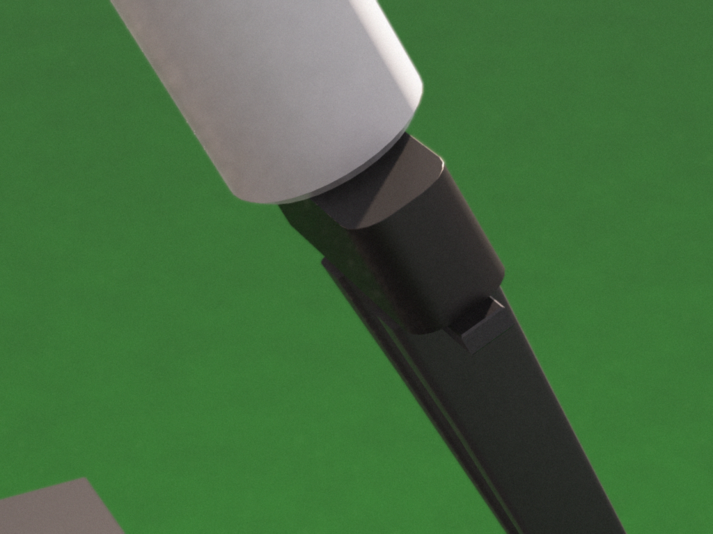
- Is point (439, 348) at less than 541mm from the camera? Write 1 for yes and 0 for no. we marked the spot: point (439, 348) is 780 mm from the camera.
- 0
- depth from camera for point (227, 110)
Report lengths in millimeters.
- 740mm
